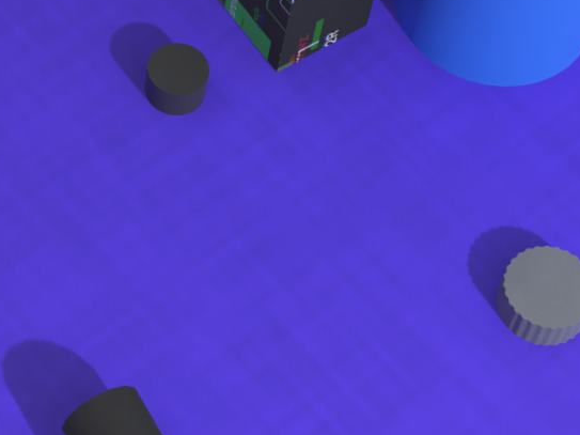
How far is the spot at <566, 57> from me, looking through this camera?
0.788 metres

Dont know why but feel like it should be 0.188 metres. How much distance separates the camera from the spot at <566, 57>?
0.788 metres

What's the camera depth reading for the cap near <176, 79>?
0.76 metres

